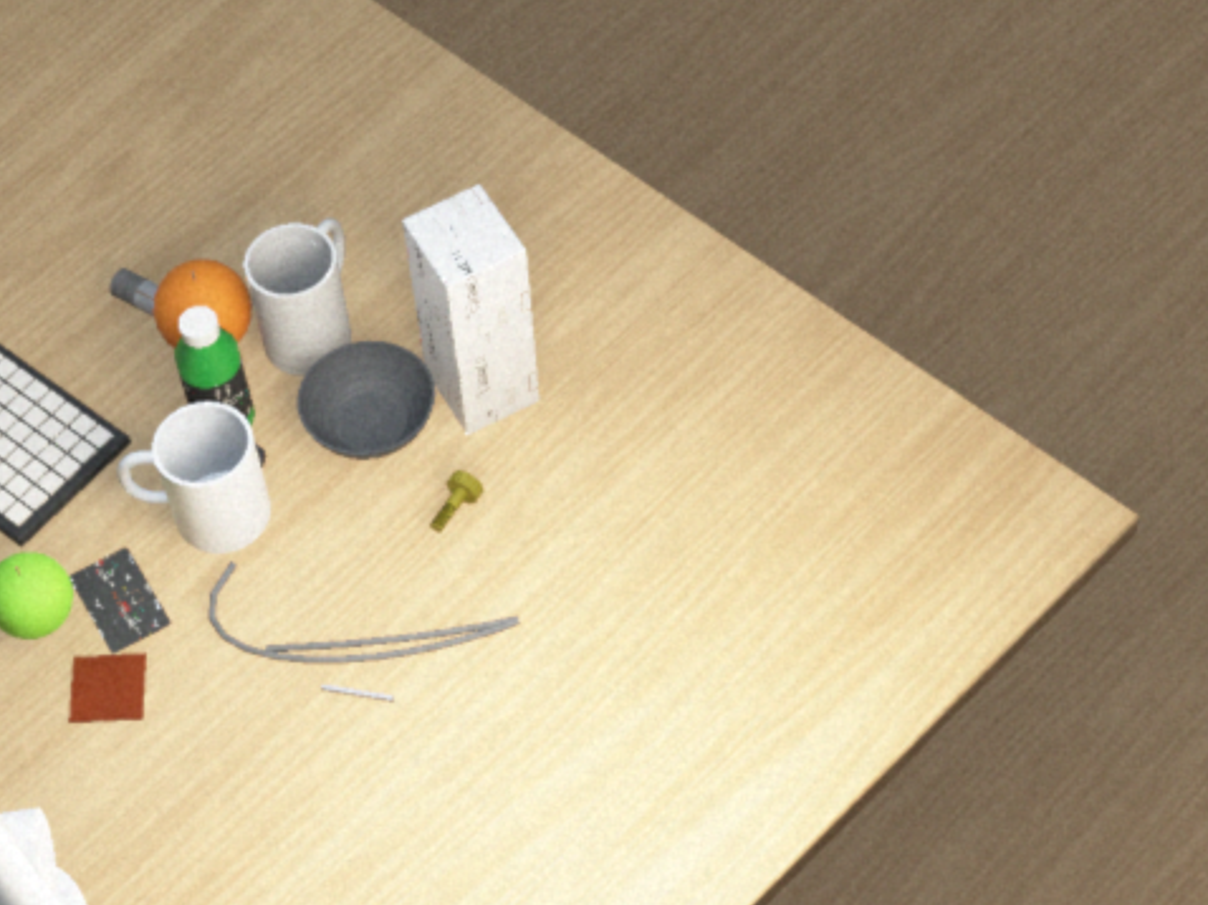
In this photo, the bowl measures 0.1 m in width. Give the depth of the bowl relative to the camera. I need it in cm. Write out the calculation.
Actual size = 10.0 cm (as stated)
Edges: (320, 444), (410, 355)
Size in pixels = √((410 − 320)² + (444 − 355)²) = 127 px
Focal length ≈ 2520 px
Distance from the camera = focal length × actual size / size in pixels = 2520 × 10.0 / 127 = 198.4 cm
